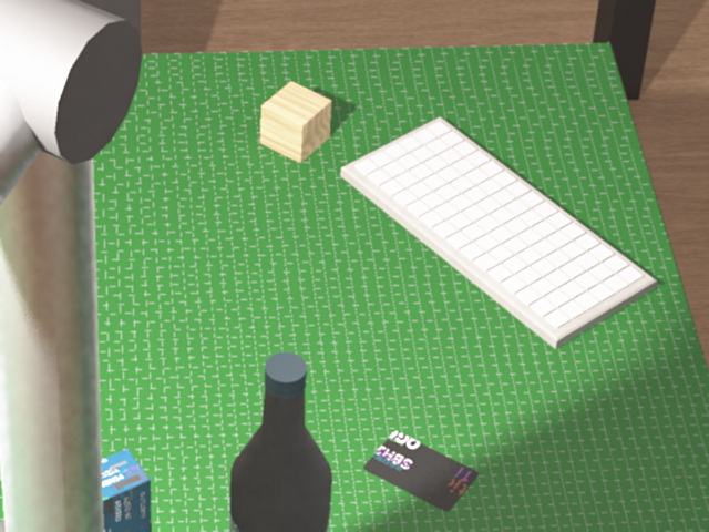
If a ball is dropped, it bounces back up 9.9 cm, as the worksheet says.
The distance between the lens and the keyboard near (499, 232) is 217 cm.
